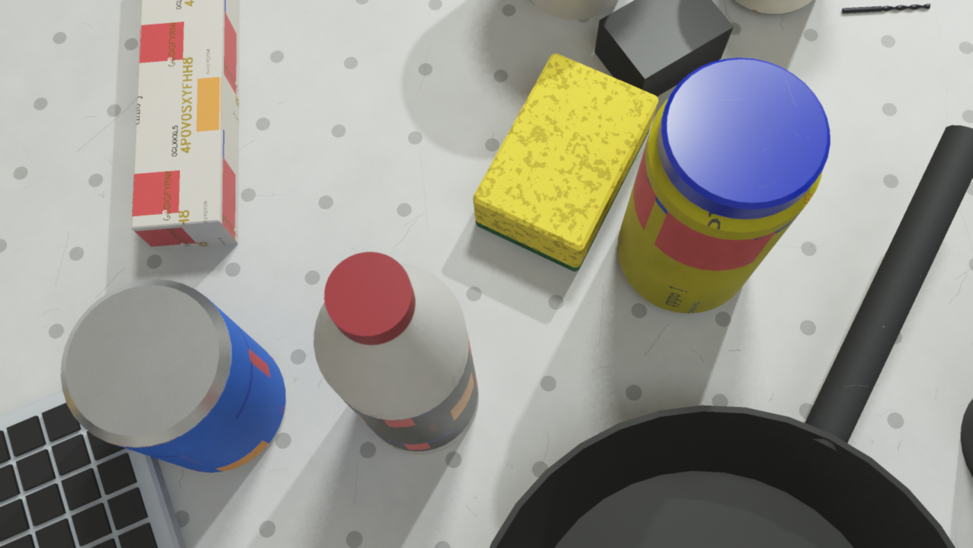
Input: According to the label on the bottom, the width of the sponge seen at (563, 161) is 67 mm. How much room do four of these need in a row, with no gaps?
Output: 268 mm.
